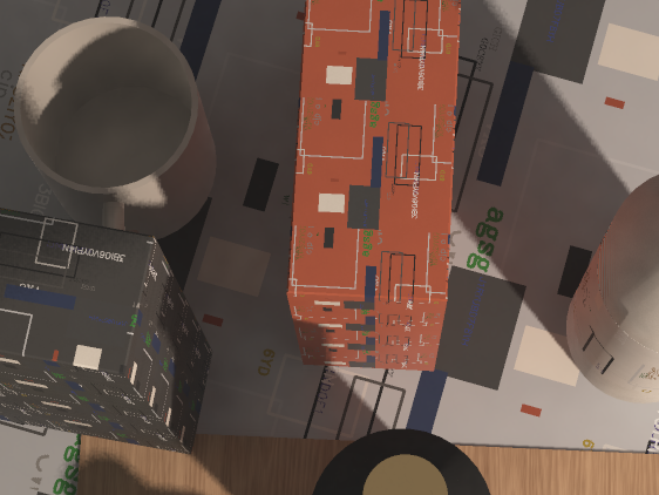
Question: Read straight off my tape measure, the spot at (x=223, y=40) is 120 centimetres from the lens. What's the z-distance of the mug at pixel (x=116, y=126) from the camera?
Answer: About 118.6 centimetres.

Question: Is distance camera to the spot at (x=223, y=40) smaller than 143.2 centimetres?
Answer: Yes.

